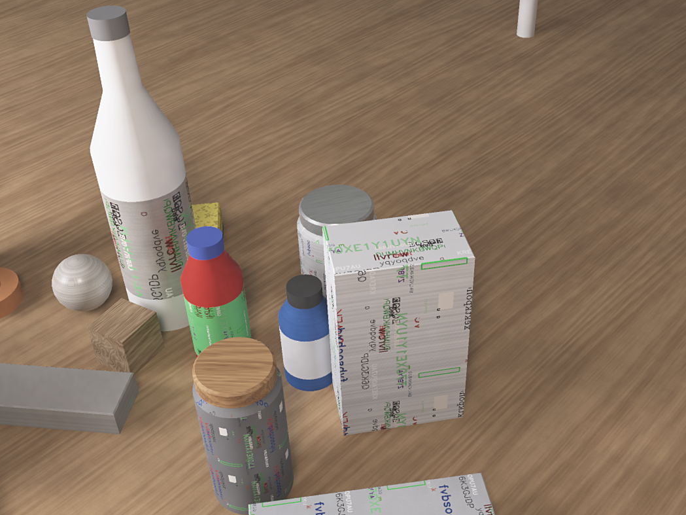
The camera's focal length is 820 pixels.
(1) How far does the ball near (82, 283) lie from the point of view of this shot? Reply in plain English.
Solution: The distance between the lens and the ball near (82, 283) is 786 mm.
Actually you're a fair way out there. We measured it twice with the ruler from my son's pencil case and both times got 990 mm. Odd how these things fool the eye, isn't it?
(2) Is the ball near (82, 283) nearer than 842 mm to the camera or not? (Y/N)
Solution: N
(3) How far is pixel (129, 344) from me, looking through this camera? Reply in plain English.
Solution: The camera is separated from pixel (129, 344) by 919 mm.
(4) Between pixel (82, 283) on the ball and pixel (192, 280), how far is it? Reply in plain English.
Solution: The 3D distance between pixel (82, 283) on the ball and pixel (192, 280) comes to 199 mm.
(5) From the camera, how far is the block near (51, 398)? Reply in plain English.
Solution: Along the camera's viewing axis, the block near (51, 398) is 875 mm out.
